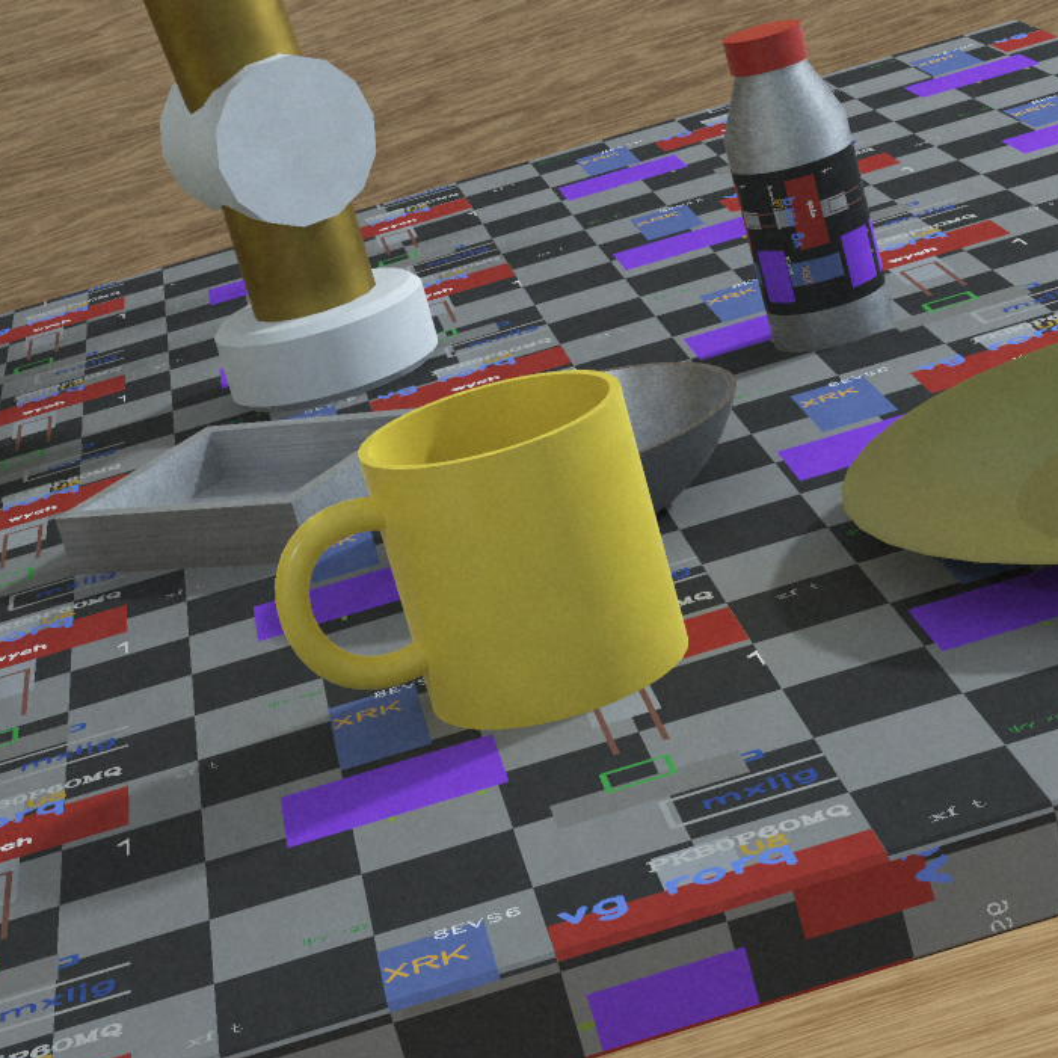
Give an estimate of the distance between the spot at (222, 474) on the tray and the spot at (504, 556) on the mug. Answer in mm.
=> 374mm
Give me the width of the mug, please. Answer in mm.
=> 111mm
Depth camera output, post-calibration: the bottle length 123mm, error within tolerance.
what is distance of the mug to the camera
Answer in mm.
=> 875mm
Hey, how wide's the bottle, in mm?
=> 46mm
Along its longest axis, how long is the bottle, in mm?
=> 123mm
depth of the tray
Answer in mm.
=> 1229mm
